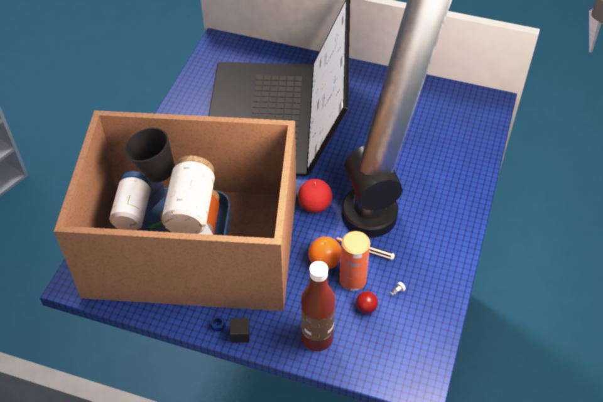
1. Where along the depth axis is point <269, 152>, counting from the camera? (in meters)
The camera sees point <269, 152> at a depth of 1.65 m.
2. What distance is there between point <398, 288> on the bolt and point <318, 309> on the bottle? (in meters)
Measured point to point, point <398, 288> on the bolt and point <318, 309> on the bottle are 0.24 m apart.
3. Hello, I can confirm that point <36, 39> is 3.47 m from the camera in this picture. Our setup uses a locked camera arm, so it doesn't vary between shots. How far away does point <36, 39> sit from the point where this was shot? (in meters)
Measured from the camera, point <36, 39> is 3.47 m away.
